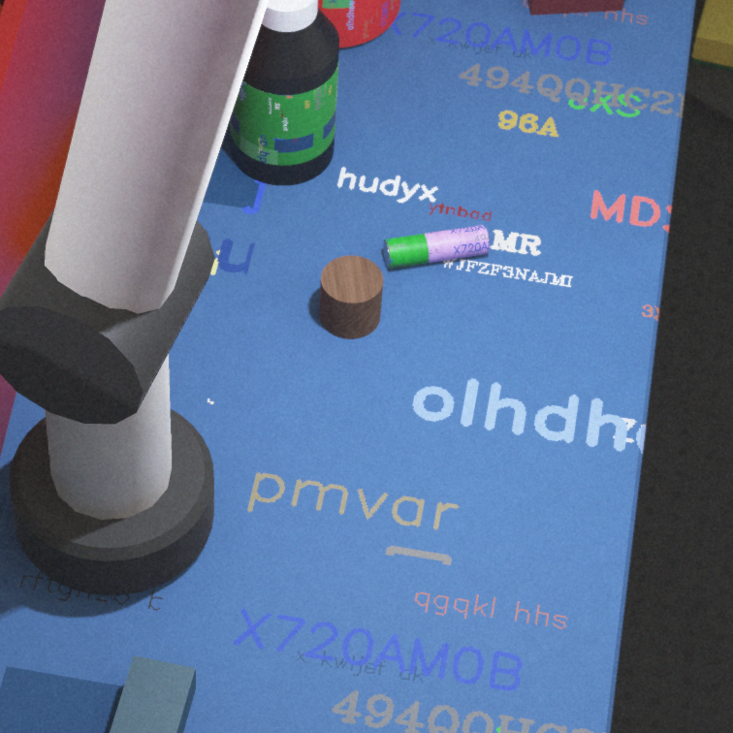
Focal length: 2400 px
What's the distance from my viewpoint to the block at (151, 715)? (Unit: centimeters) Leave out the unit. 98.7
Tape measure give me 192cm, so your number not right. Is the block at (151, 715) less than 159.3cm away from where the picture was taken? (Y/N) N
